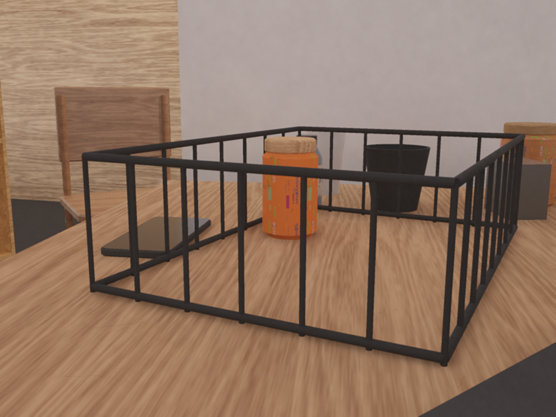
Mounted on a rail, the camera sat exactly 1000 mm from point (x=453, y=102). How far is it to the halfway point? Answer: That would be 500 mm.
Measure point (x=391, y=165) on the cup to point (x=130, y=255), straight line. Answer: I get 354 mm.
